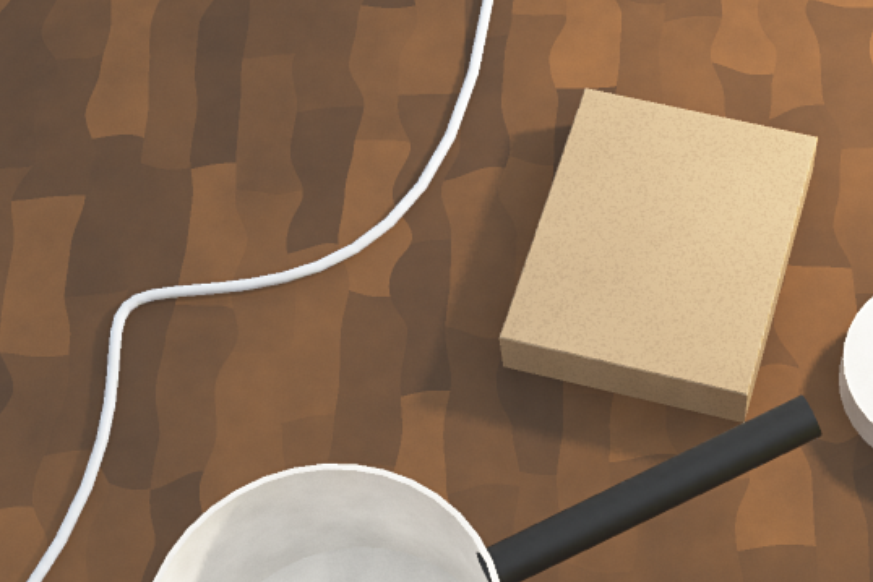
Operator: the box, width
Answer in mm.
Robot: 139
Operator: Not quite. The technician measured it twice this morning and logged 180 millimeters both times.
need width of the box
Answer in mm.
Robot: 180
